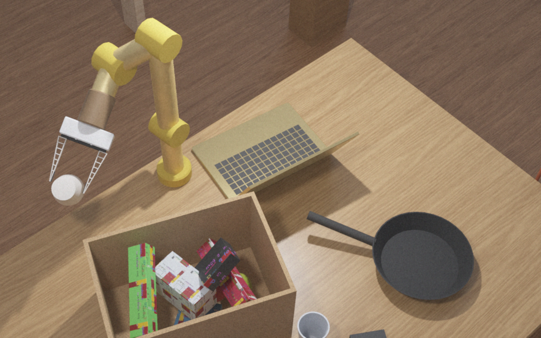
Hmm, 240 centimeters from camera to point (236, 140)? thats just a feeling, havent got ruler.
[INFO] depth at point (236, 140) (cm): 205
